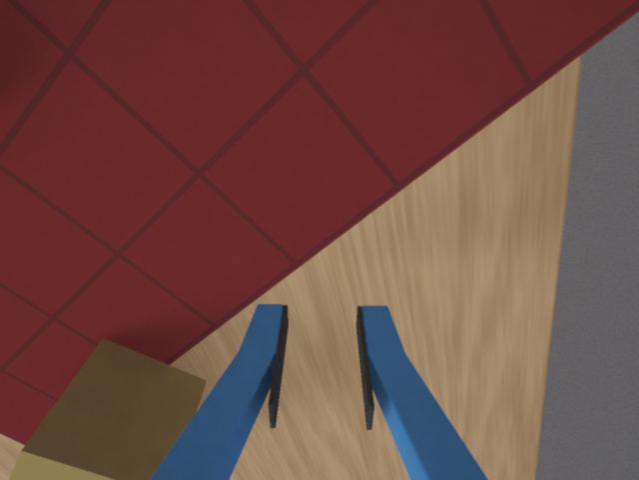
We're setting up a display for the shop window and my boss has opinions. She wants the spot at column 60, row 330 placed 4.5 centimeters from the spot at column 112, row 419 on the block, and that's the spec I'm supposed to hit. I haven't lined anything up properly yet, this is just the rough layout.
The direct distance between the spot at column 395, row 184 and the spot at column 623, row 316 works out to 137.8 centimeters.
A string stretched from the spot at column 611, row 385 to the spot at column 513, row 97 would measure 161.4 centimeters.
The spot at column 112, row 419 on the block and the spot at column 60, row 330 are 5 centimeters apart.
